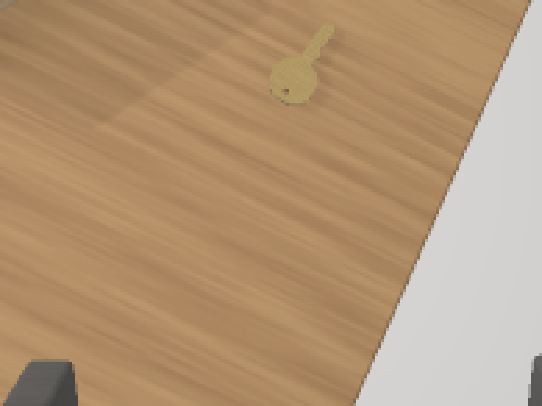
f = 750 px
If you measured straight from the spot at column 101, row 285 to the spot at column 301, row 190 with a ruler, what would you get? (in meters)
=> about 0.111 metres
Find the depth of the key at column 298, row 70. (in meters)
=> about 0.395 metres
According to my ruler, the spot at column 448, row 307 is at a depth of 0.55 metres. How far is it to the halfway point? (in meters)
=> 0.275 metres
